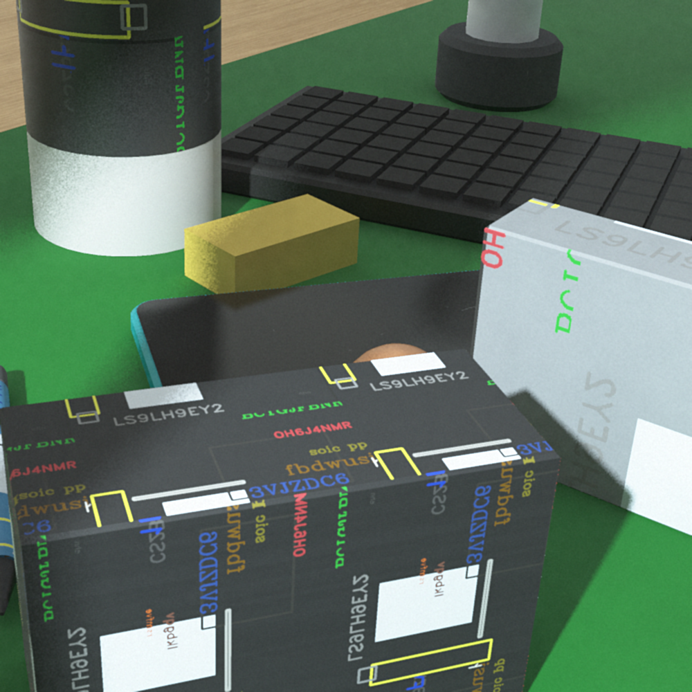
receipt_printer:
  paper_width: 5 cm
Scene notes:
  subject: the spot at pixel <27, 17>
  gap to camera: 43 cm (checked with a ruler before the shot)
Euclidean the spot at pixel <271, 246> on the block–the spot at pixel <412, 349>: 11 cm
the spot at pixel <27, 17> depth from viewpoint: 43 cm
